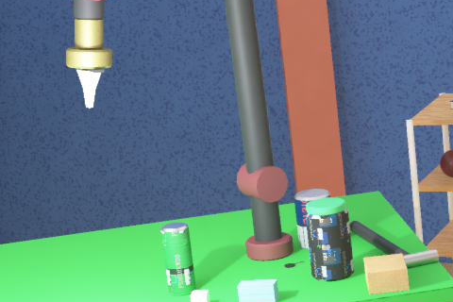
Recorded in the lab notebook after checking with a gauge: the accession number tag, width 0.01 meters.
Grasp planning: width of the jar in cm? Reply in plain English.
roughly 8 cm
